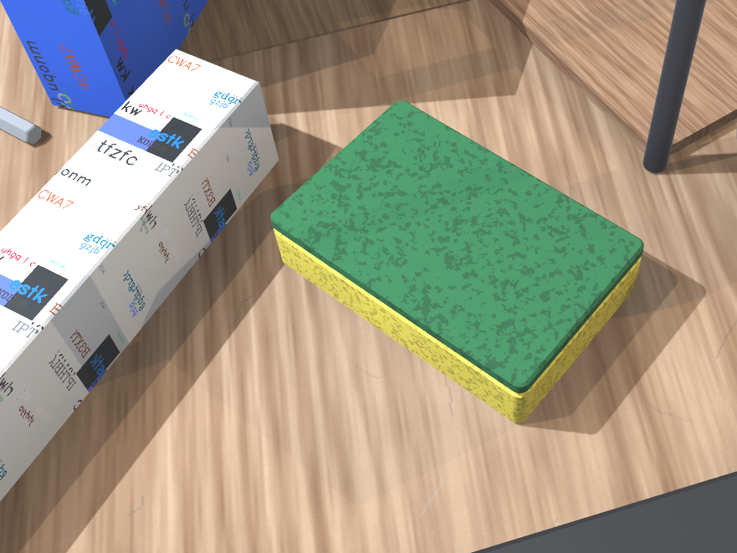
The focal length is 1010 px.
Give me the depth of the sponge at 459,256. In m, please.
About 0.341 m
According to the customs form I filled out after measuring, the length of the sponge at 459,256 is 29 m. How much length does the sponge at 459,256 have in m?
That 29 m doesn't fit this picture. I'd estimate 0.113 m.
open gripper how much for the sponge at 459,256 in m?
About 0.076 m
